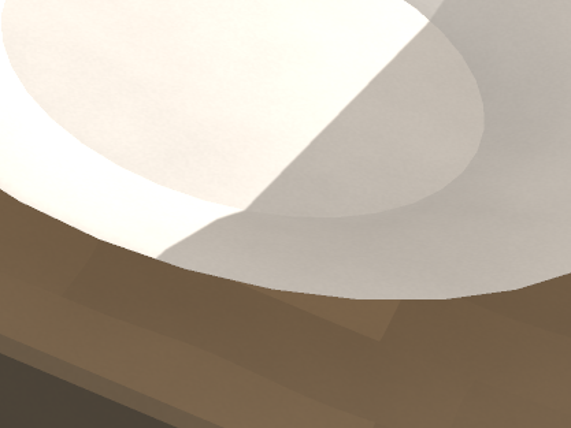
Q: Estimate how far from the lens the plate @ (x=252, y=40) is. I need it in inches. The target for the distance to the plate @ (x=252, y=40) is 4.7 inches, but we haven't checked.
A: 18.9
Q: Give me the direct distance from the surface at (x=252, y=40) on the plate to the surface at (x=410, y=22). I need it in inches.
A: 1.4
